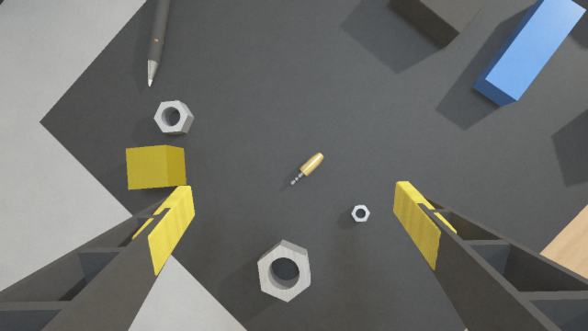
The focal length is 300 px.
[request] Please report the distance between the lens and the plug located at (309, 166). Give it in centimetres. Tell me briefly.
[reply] I'd say 24.6 centimeters.
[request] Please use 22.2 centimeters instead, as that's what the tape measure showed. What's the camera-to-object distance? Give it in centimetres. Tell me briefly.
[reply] Using the given value, 22.2 centimeters.
